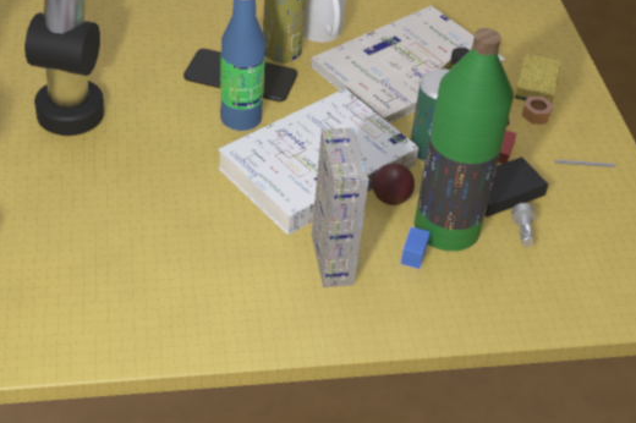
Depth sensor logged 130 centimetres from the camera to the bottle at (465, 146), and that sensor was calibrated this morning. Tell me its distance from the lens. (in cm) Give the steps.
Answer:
Distance = 130.0 cm, as given
Answer: 130.0 cm
